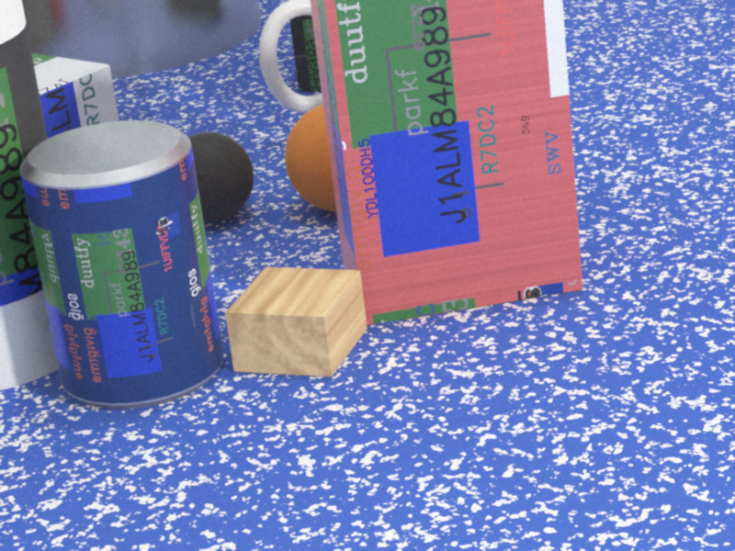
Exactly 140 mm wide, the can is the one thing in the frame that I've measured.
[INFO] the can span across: 140 mm
